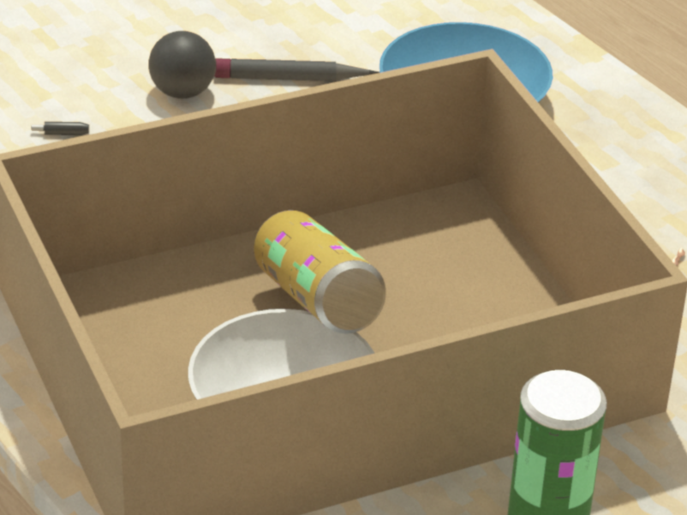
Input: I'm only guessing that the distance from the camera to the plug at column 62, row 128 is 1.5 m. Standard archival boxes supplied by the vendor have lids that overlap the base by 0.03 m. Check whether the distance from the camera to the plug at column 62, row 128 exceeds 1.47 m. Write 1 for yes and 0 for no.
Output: 1
